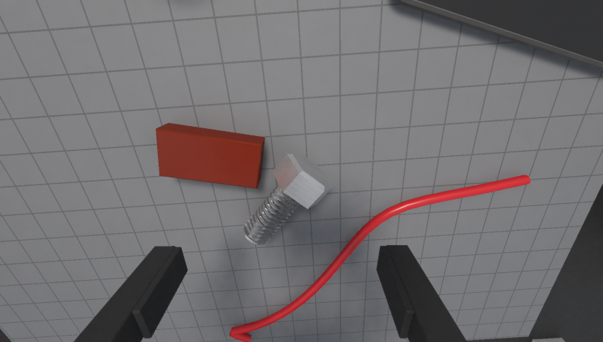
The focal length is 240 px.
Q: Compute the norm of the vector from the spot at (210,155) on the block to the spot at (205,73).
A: 4.7 cm
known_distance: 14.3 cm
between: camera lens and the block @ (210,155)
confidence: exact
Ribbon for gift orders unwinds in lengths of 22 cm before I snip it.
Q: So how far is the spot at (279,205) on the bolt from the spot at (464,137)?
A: 12.8 cm
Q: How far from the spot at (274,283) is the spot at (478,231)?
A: 17 cm
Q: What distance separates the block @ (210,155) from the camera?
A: 14.3 cm
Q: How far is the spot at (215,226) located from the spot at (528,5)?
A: 22.6 cm
